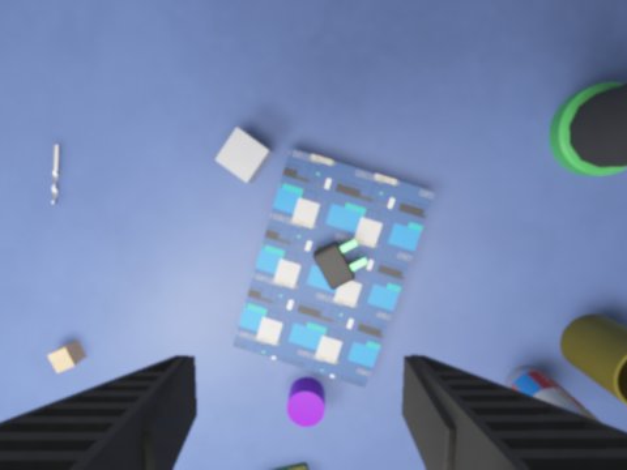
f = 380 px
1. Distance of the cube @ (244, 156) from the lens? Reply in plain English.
Roughly 37.5 cm.
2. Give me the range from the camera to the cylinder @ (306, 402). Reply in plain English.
Depth: 41.8 cm.
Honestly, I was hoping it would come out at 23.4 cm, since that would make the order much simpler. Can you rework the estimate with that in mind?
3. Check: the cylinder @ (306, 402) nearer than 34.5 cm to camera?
no
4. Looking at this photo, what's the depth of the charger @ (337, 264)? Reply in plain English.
38.7 cm or so.
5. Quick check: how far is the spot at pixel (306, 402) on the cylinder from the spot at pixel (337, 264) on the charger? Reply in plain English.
Straight line: 16.3 cm.
